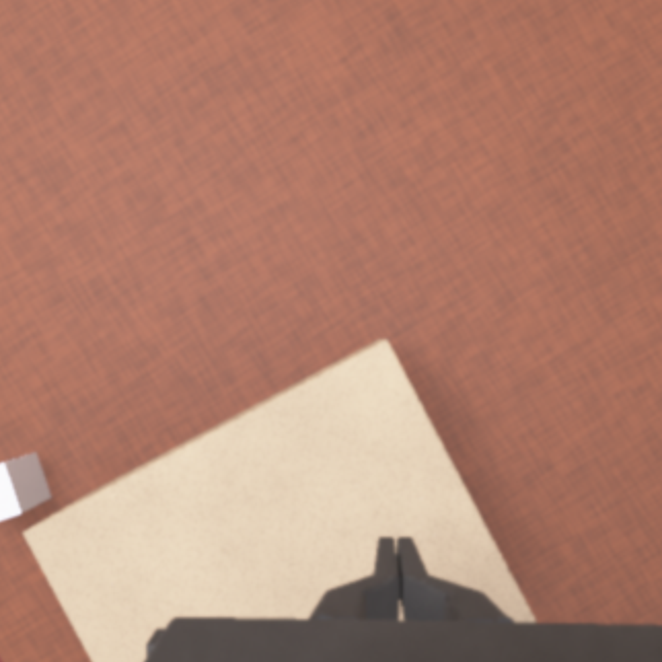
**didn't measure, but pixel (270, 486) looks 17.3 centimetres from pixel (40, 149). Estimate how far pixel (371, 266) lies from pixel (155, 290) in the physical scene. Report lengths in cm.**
10.7 centimeters

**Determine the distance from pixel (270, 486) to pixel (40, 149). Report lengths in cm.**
20.2 centimeters

